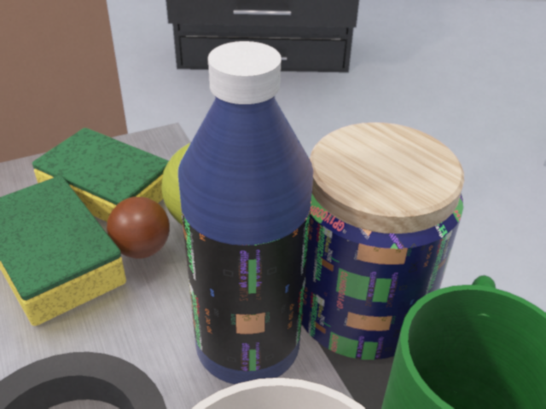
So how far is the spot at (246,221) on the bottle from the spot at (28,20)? Roughly 505 mm.
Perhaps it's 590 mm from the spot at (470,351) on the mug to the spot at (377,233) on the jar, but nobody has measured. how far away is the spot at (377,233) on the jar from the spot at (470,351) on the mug Roughly 76 mm.
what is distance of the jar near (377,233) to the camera Roughly 302 mm.
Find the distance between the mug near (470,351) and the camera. Roughly 306 mm.
